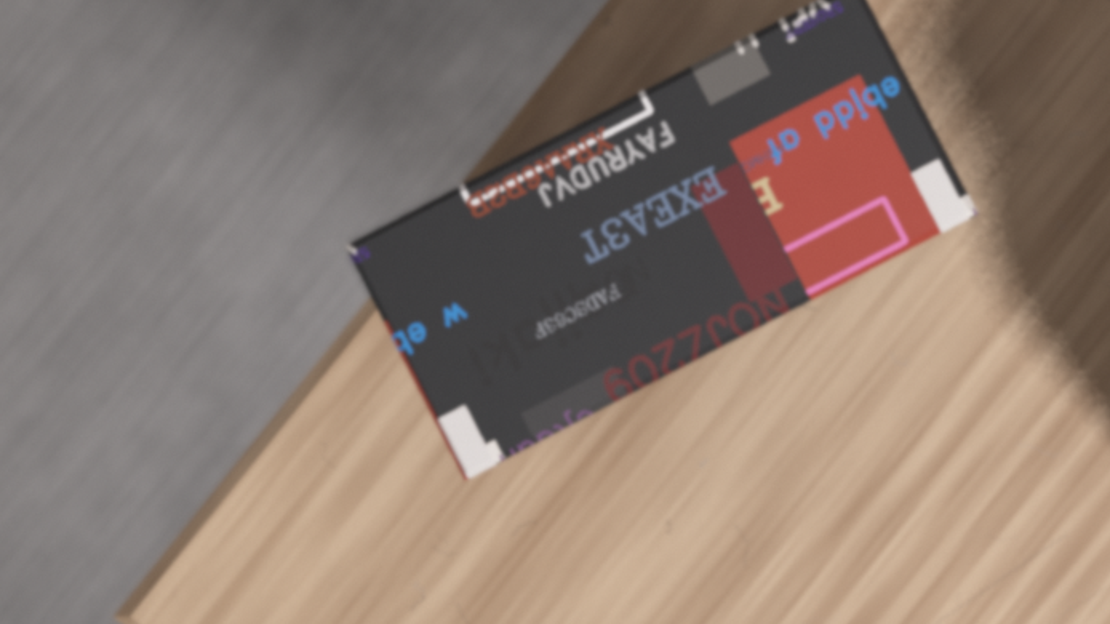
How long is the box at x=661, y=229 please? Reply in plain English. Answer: It's about 6.1 cm long.
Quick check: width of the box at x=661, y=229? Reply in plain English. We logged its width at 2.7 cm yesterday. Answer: 2.7 cm wide.
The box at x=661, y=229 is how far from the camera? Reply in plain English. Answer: The camera is 29.3 cm from the box at x=661, y=229.
